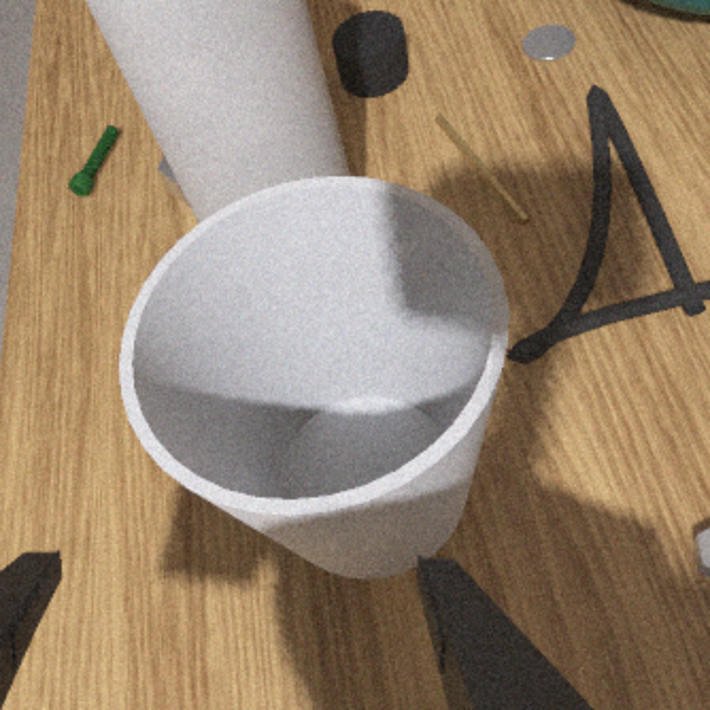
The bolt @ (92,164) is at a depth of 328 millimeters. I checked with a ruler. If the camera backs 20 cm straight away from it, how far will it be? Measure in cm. 52.8 cm.
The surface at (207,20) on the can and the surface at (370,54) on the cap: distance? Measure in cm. About 14.2 cm.
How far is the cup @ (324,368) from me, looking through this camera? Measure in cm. About 24 cm.
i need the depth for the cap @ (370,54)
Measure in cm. About 31.1 cm.
